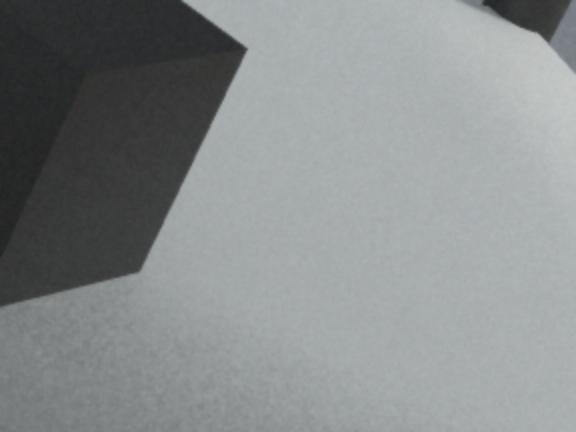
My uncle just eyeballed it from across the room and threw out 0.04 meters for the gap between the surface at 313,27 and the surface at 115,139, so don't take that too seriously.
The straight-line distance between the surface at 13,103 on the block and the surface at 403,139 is 0.17 meters.
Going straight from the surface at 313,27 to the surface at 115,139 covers 0.183 meters.
